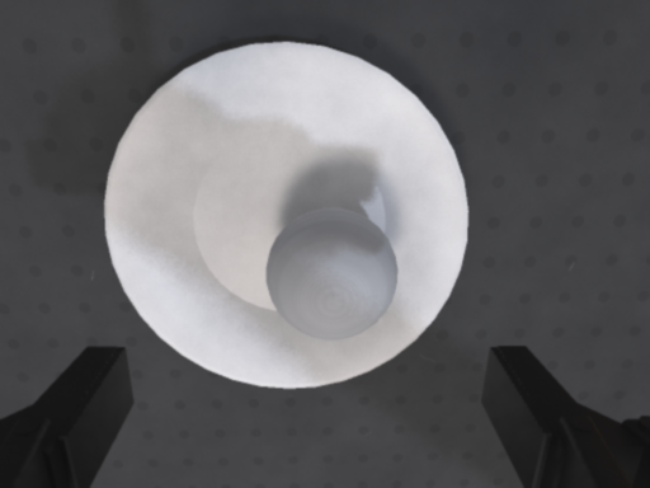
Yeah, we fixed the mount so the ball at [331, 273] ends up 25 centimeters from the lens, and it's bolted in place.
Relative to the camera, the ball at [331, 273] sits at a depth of 25 centimeters.
